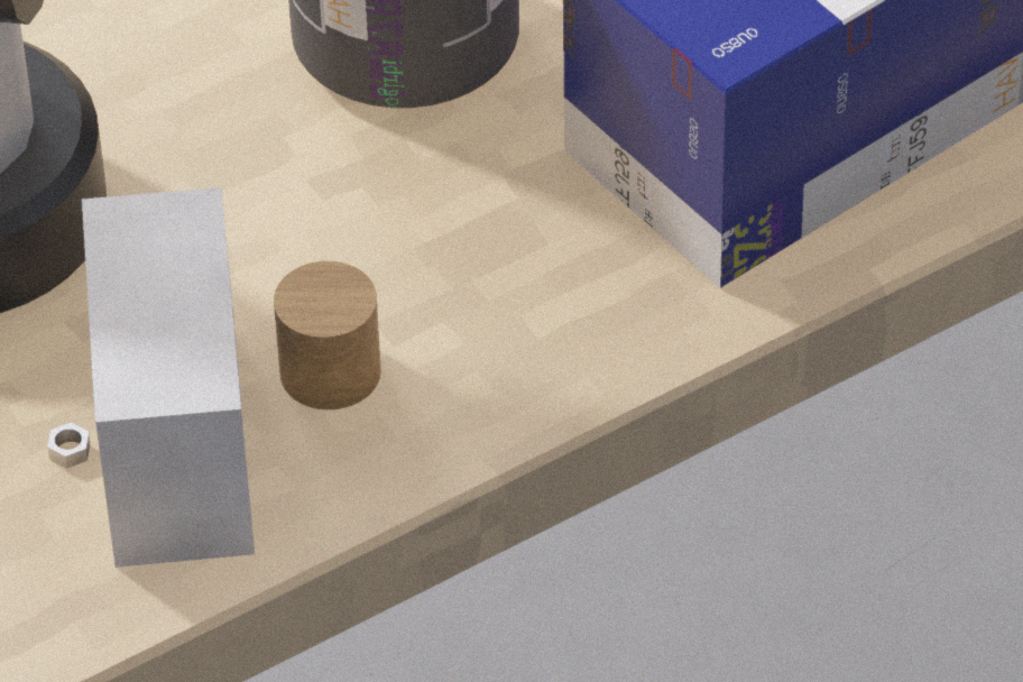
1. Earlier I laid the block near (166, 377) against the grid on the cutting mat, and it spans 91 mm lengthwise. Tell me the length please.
The answer is 91 mm.
